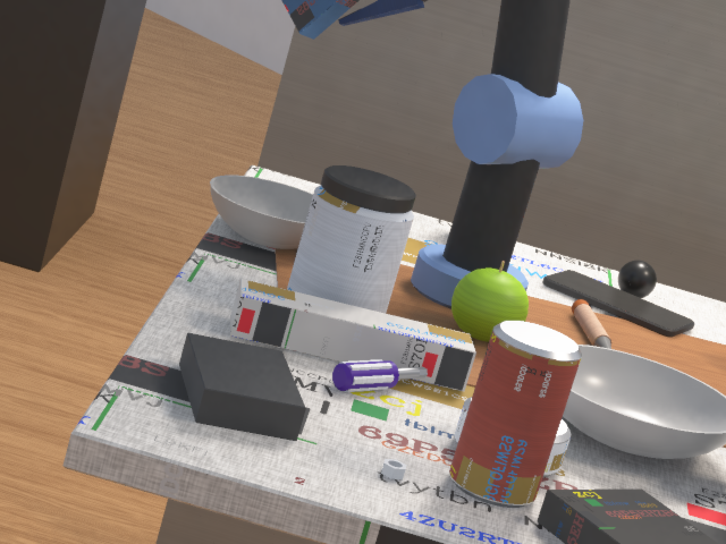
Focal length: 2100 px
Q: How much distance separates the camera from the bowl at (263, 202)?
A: 2.04 m.
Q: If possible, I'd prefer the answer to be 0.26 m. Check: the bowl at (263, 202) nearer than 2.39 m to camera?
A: Yes.
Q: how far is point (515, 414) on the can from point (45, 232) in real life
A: 2.27 m.
